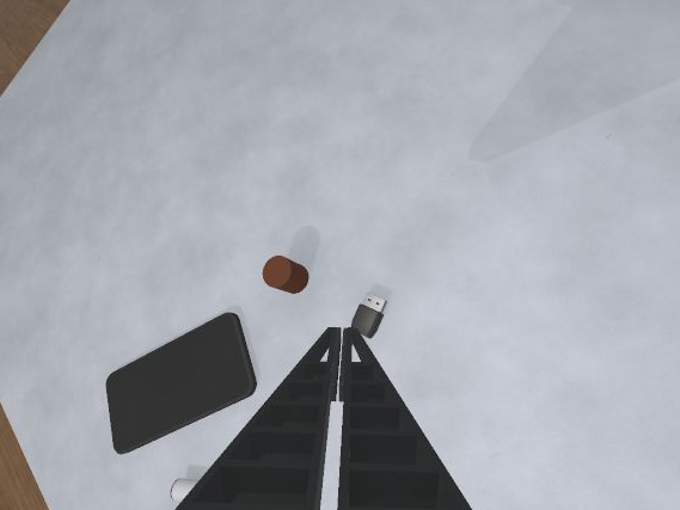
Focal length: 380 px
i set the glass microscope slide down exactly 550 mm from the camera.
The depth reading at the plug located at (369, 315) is 257 mm.
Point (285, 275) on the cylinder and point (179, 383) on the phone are 131 mm apart.
